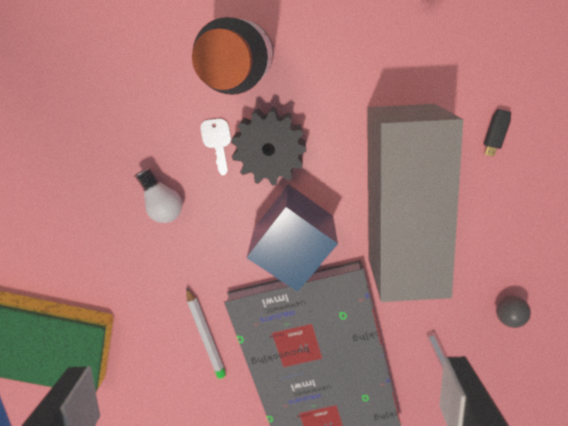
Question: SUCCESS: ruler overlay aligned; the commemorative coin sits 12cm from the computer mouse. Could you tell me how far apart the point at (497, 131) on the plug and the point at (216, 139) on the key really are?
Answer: Between the point at (497, 131) on the plug and the point at (216, 139) on the key, the distance is 21.2cm.

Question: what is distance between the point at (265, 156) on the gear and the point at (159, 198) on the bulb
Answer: Taking depth into account, the point at (265, 156) on the gear and the point at (159, 198) on the bulb are 8.6cm apart.

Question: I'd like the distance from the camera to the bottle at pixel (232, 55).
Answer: The distance between the lens and the bottle at pixel (232, 55) is 24.7cm.

